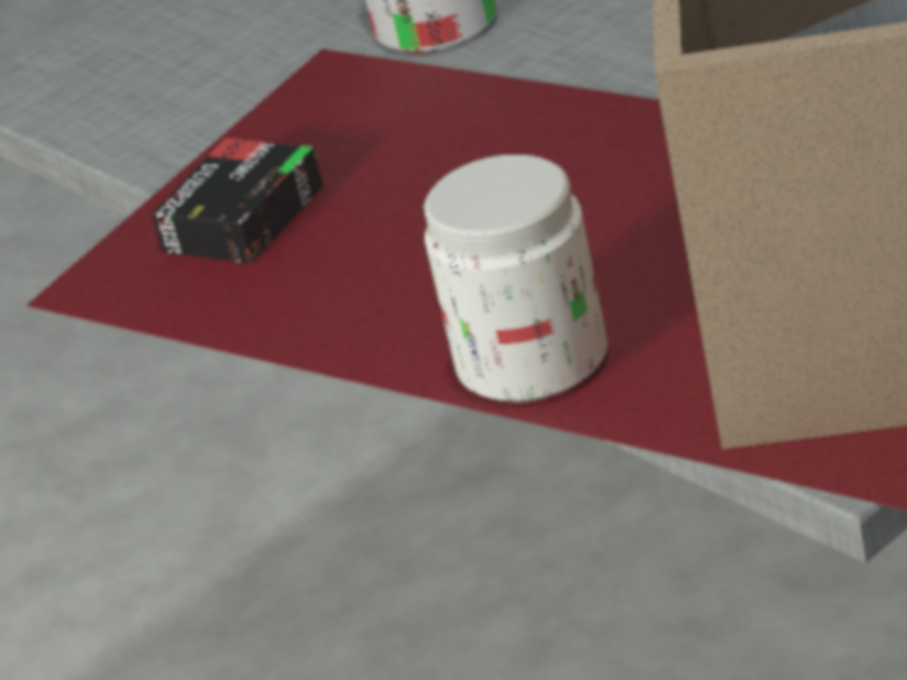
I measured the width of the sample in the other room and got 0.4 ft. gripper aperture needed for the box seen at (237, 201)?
0.3 ft.

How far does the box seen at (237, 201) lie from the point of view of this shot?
5.3 ft.

